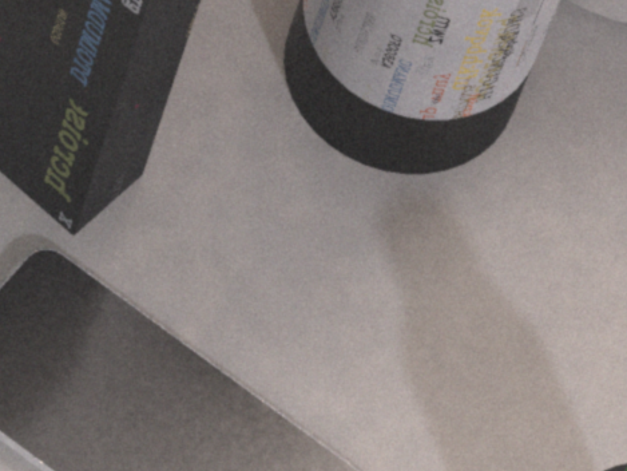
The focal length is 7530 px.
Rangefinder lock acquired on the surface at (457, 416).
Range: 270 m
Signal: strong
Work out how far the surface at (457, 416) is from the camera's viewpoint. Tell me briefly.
Roughly 270 centimeters. The 270 m figure must have the wrong number or unit.
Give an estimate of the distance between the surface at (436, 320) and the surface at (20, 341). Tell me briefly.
It comes to 16 centimeters.
